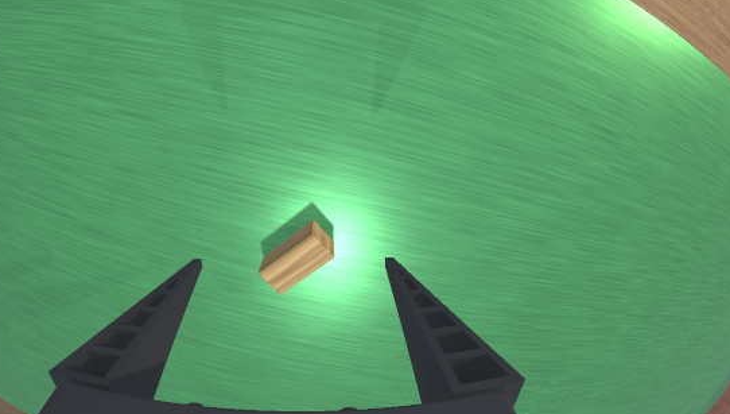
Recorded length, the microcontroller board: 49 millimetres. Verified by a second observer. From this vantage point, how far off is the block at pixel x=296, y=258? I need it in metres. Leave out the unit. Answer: 0.251
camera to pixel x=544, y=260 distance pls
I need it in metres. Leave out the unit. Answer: 0.303
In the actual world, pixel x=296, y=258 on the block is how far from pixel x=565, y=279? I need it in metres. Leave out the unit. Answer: 0.241
